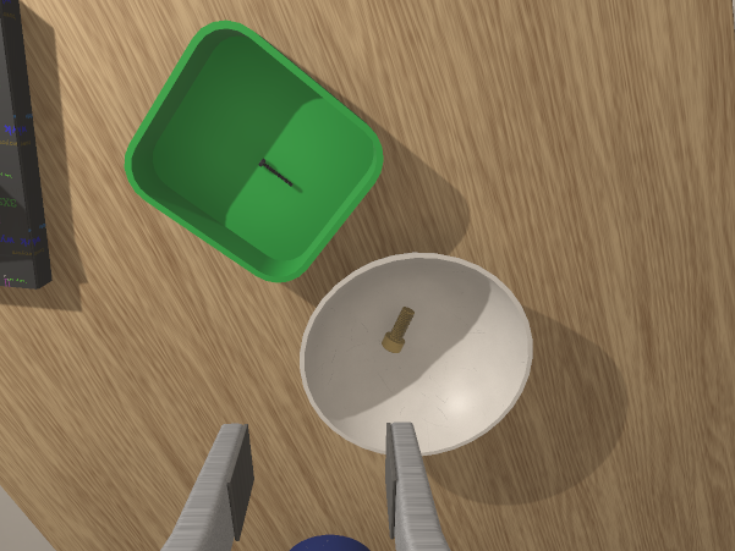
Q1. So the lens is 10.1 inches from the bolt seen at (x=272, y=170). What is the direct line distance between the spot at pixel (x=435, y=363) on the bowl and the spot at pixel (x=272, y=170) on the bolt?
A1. Straight line: 6.2 inches.

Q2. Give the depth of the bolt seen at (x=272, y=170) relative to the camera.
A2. From what you told me, 10.1 inches.

